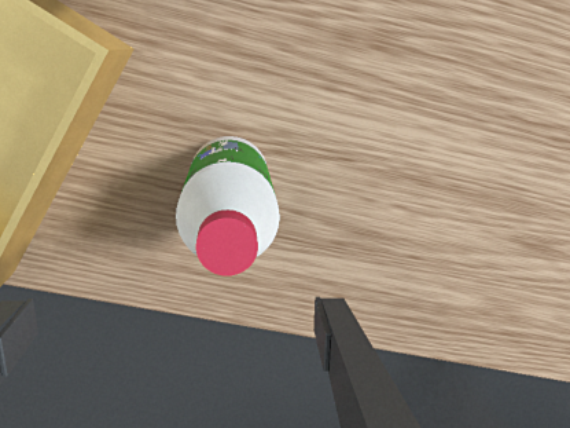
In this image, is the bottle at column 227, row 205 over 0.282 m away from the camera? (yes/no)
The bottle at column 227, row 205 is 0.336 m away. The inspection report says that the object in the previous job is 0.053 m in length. Yes.
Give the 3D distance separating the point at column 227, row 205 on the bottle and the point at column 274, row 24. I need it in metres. 0.205 m.
